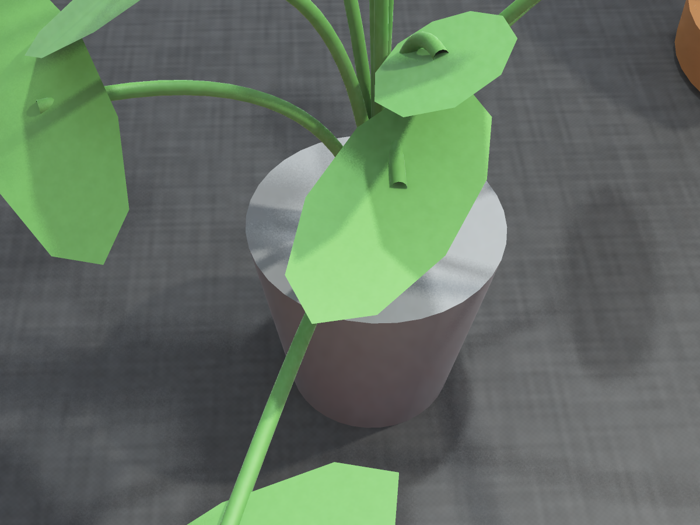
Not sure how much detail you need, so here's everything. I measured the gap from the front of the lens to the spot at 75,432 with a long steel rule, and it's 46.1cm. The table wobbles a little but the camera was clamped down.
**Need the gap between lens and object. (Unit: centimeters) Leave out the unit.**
46.1

